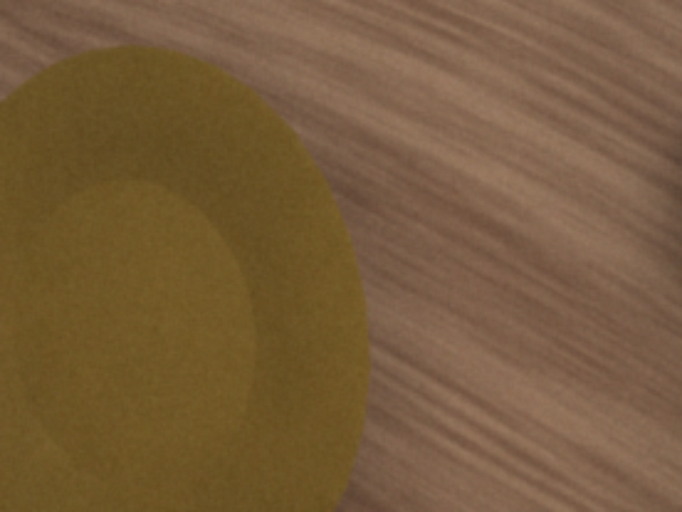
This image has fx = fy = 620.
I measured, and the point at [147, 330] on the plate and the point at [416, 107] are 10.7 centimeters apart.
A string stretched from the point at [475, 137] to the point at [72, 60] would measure 12.7 centimeters.
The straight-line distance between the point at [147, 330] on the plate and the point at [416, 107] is 10.7 centimeters.
